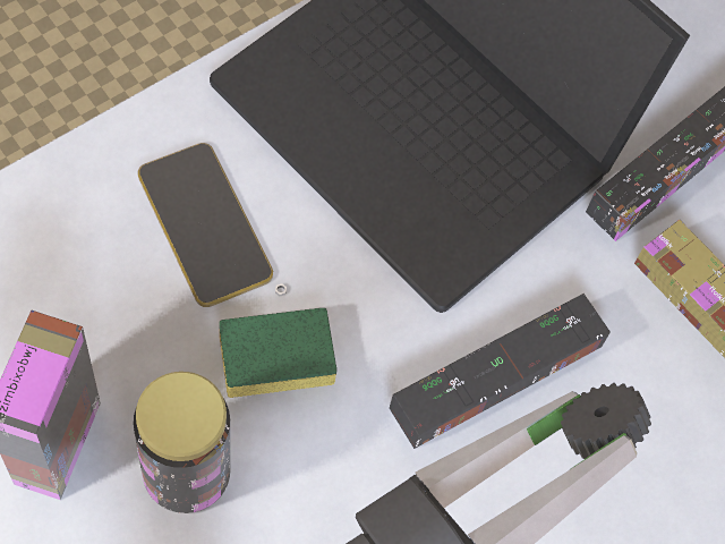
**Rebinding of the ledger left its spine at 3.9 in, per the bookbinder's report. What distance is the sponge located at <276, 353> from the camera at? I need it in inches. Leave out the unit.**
51.5

